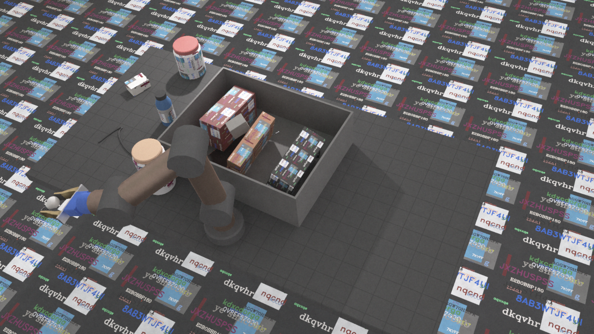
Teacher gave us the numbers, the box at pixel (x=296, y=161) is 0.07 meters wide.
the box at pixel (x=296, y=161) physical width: 0.07 meters
